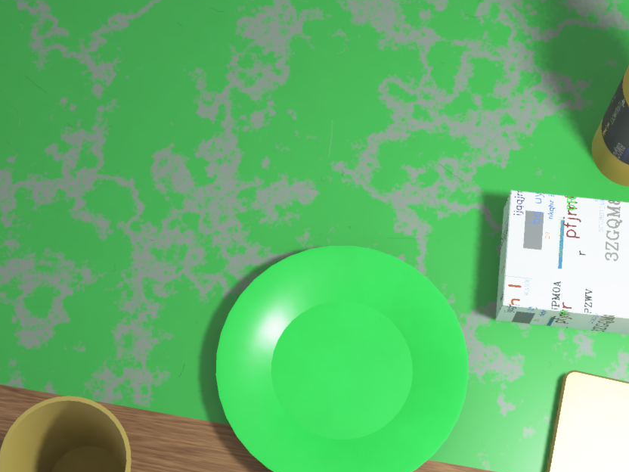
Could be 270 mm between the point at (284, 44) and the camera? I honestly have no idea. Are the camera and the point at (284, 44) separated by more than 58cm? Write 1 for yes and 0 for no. 1
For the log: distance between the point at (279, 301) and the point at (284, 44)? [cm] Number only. 21.6
